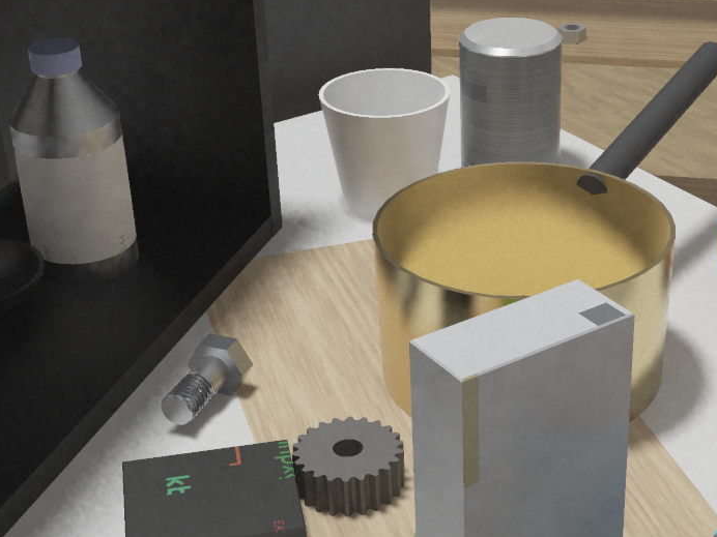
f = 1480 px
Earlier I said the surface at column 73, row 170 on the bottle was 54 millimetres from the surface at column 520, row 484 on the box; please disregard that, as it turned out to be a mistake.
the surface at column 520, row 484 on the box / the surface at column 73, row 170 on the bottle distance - 439 millimetres
